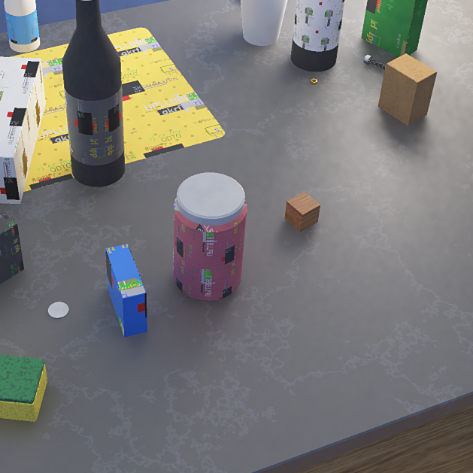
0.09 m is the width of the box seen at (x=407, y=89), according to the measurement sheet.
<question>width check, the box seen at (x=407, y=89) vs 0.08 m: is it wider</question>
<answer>Yes</answer>
